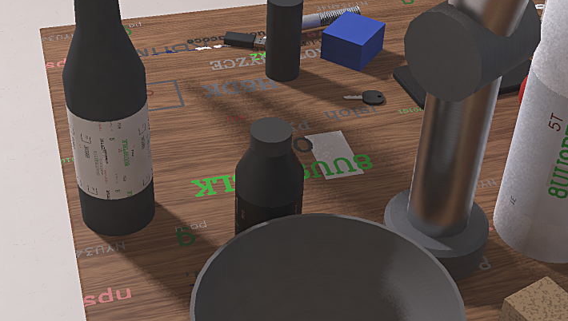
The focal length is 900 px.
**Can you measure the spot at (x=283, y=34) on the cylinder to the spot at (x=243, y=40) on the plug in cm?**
8.8

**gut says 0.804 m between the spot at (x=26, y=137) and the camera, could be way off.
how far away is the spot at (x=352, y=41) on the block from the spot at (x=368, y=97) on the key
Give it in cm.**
6.7

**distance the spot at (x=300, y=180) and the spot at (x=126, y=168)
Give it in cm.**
13.7

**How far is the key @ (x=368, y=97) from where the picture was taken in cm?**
88.5

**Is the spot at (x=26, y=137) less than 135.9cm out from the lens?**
no

